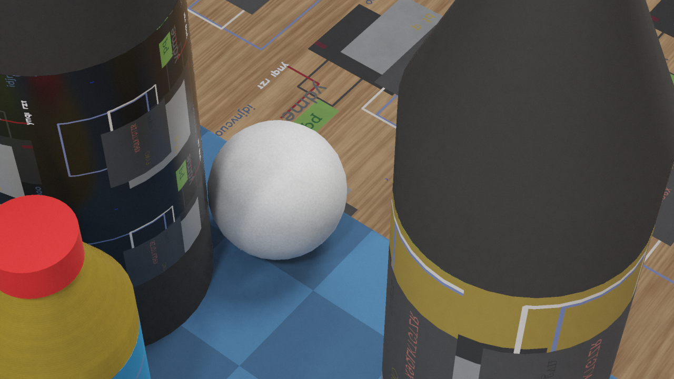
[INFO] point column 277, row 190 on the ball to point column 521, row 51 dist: 21.3 cm
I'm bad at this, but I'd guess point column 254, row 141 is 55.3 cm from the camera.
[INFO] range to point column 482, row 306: 37.1 cm
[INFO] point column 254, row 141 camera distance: 52.7 cm
